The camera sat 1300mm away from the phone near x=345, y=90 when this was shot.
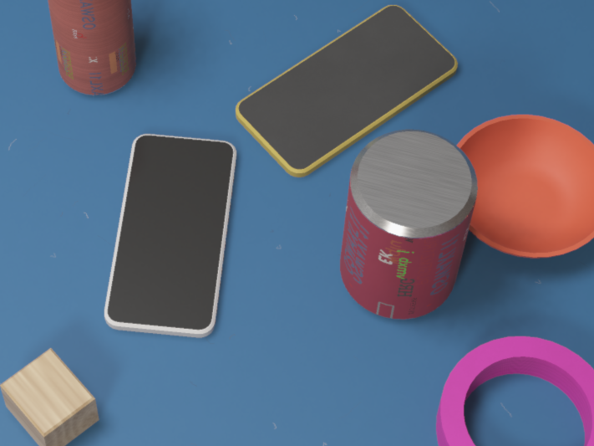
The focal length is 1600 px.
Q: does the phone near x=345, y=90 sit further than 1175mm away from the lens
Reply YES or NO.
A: YES
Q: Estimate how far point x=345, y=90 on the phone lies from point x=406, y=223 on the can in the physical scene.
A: 234mm
